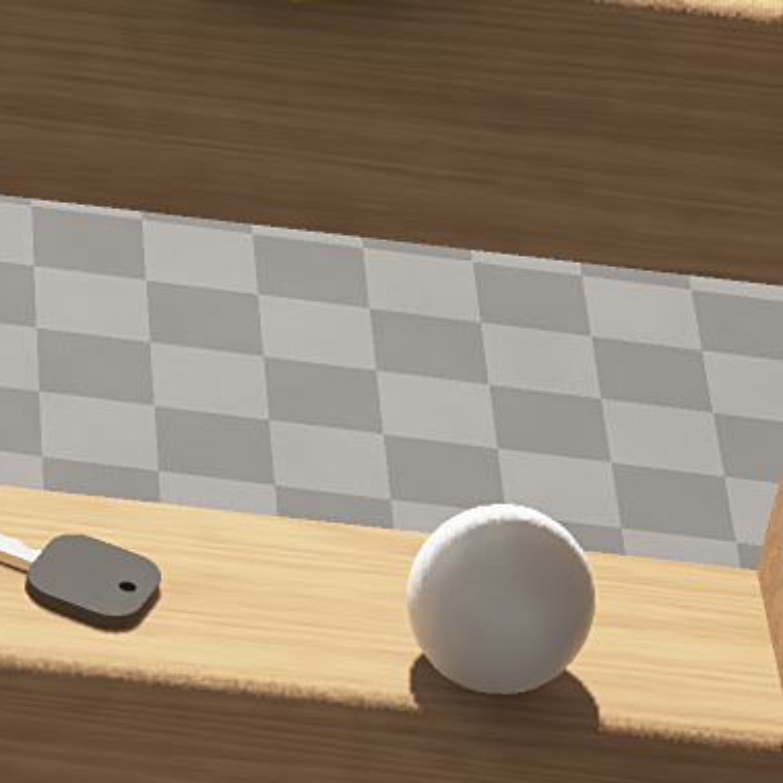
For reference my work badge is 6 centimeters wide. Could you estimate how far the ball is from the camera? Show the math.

Actual size: about 4.0 cm
Endpoints: (408, 599), (593, 599)
Size in pixels = 593 - 408 = 185 px
Focal length: about 7370 px
Depth = focal length * actual size / size in pixels = 7370 * 4.0 / 185 = 159.4 cm
